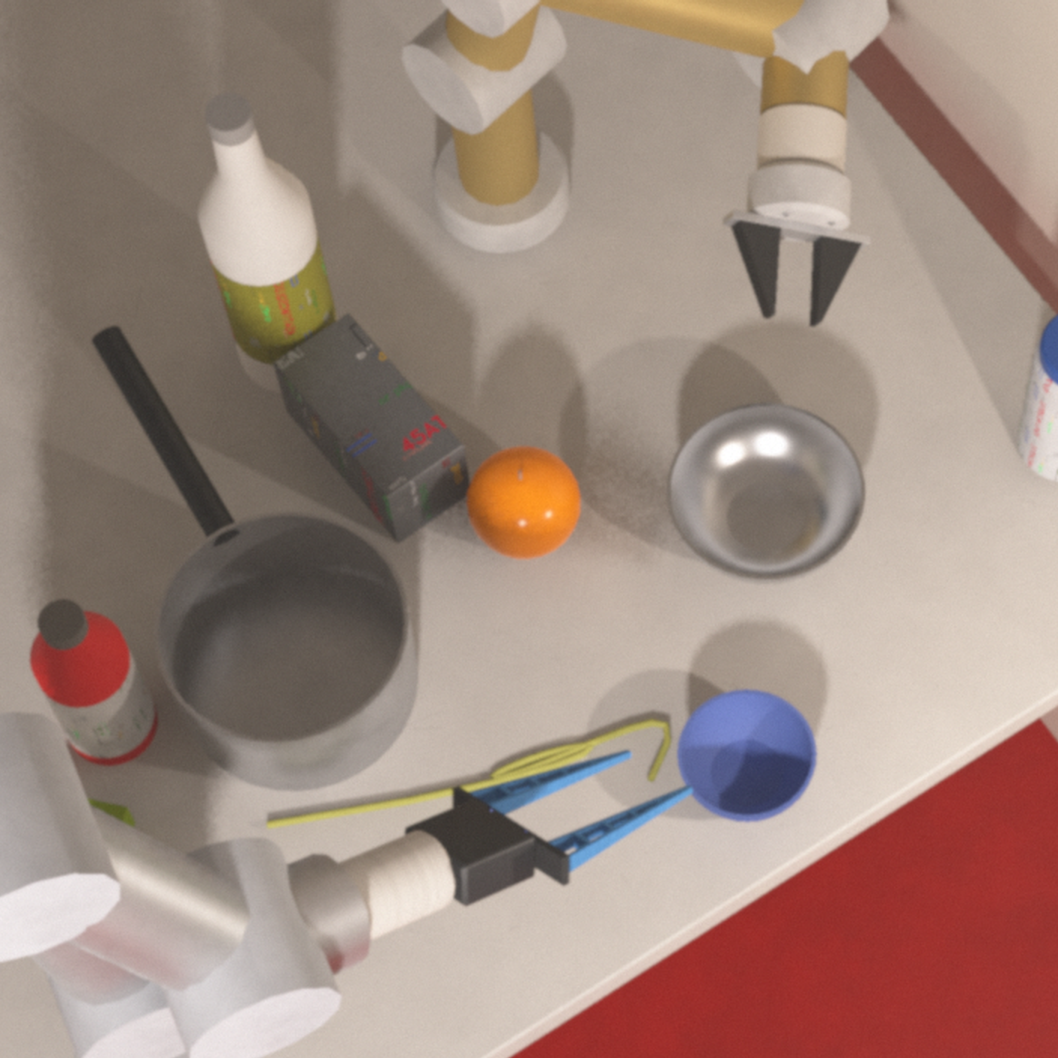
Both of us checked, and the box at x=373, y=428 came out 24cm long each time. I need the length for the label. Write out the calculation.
Actual size ≈ 24.0 cm (from the question)
So the length is 24.0 cm.
